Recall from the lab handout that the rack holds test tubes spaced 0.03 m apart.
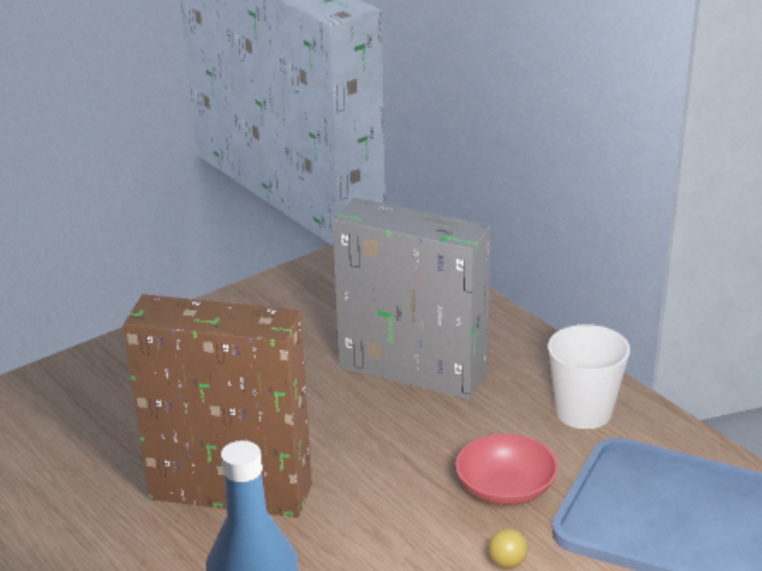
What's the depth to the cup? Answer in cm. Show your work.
Real size ≈ 11.8 cm
Edges: (589, 324), (589, 427)
Size in the image = 427 − 324 = 103 px
Focal length ≈ 1510 px
Distance from the camera = focal length × real size / size in the image = 1510 × 11.8 / 103 = 173.0 cm
